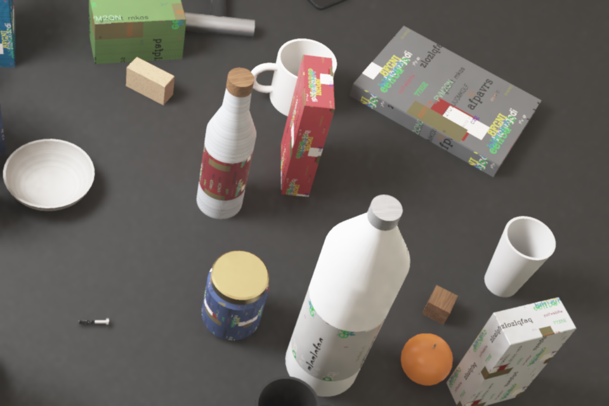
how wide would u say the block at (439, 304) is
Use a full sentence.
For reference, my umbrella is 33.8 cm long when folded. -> The width across the block at (439, 304) works out to 3.1 cm.
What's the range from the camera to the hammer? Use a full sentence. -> Relative to the camera, the hammer sits at a depth of 138.1 cm.
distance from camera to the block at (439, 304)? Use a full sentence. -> The camera is separated from the block at (439, 304) by 114 cm.
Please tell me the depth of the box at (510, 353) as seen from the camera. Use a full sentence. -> Relative to the camera, the box at (510, 353) sits at a depth of 97.6 cm.
